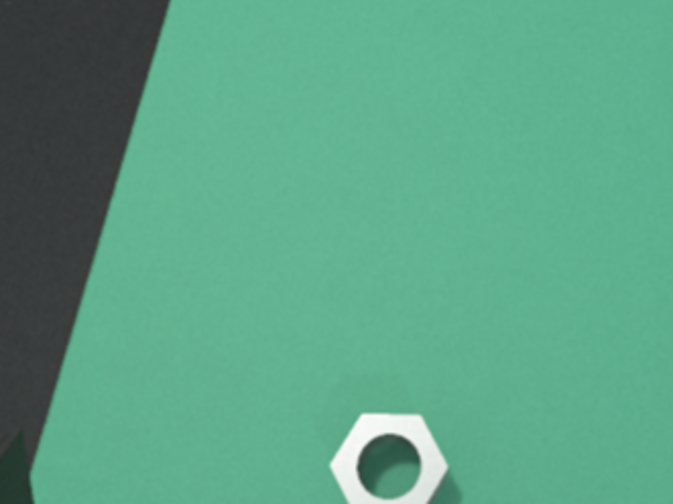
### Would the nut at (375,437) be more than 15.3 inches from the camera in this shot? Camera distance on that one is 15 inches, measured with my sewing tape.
nope

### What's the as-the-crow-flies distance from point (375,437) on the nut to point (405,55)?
6.9 inches

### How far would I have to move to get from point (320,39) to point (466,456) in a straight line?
7.9 inches

